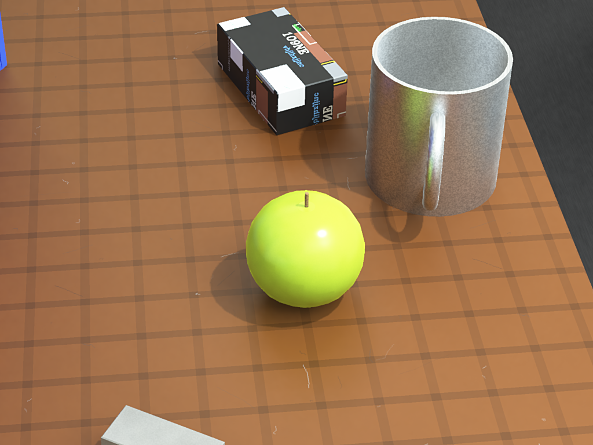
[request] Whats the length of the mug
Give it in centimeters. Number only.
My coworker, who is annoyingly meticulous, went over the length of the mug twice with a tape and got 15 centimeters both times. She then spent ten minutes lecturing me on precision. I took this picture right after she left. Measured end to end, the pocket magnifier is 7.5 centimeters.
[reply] 15
